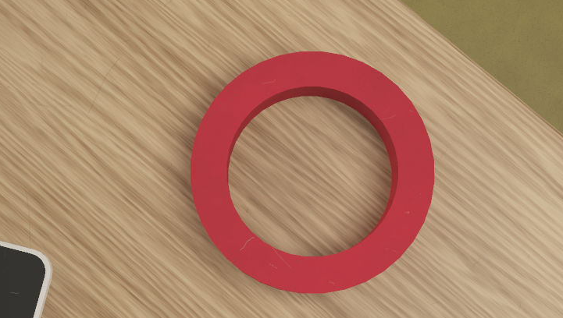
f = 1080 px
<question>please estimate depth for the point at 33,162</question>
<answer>~49.9 cm</answer>
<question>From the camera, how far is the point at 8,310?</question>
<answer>~48.2 cm</answer>
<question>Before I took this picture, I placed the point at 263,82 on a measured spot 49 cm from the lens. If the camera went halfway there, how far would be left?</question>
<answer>24.5 cm</answer>
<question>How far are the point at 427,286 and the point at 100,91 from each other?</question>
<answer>~18 cm</answer>
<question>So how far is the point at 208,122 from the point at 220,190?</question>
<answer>~3.1 cm</answer>
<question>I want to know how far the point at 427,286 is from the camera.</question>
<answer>~50.5 cm</answer>
